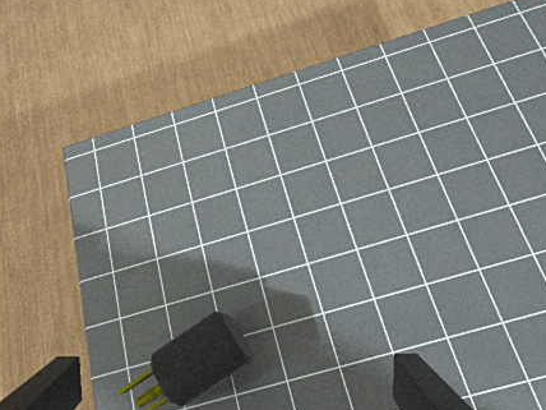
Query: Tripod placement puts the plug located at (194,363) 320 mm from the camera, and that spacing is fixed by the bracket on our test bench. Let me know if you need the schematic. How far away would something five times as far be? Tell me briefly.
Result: That would be 1600 mm.
